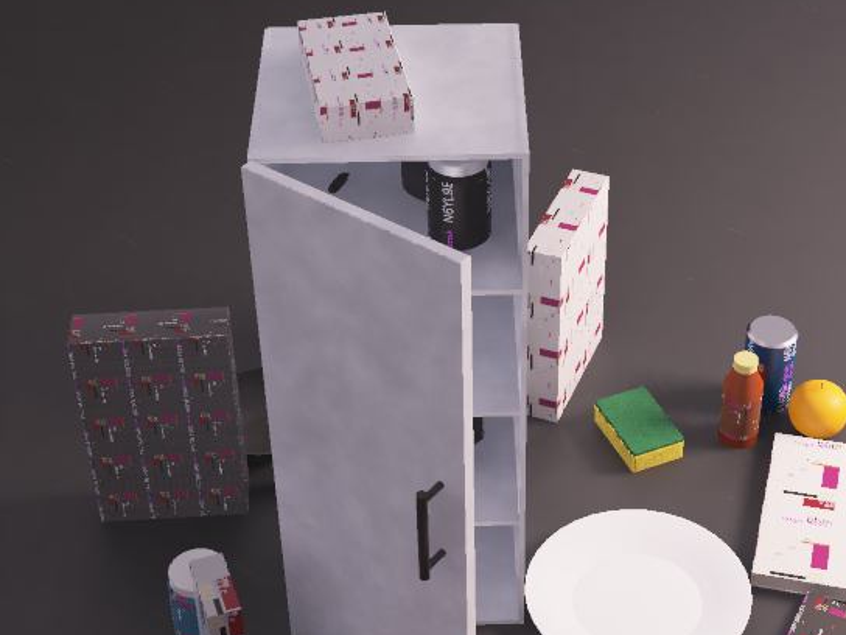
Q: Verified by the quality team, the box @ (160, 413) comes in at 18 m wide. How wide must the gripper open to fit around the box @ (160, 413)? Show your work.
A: 18 m can't be right, so I'll go by the picture.
Depth ≈ 210.5 cm
Edge pixels: (83, 423), (239, 404)
Apparent span = √((239 - 83)² + (423 - 404)²) = 157 px
Focal length ≈ 1800 px
True span = depth · apparent span / focal length = 210.5 · 157 / 1800 = 18.4 cm
